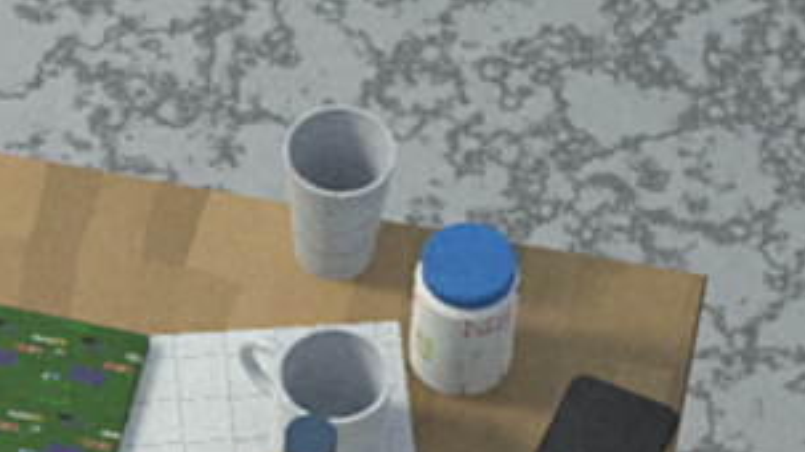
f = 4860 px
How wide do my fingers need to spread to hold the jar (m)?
roughly 0.06m
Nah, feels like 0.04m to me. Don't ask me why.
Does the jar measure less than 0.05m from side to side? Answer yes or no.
no
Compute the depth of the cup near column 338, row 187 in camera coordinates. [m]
roughly 3.15m
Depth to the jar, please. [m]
roughly 3.02m
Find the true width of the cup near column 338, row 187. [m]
roughly 0.06m
